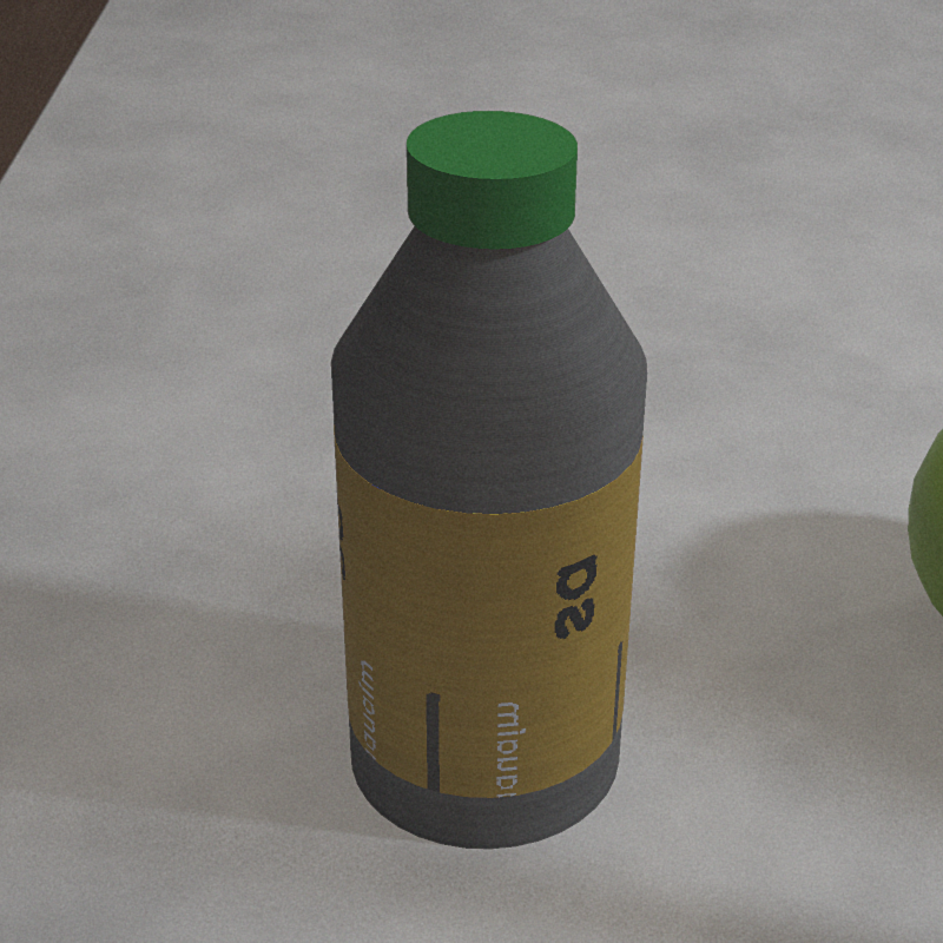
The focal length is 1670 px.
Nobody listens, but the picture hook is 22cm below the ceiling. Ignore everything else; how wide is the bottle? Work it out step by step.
Depth ≈ 31.5 cm
Opposite edges: (336, 479), (639, 479)
Span in the image = 639 - 336 = 303 px
Actual span = depth · span in the image / focal length = 31.5 · 303 / 1670 = 5.7 cm
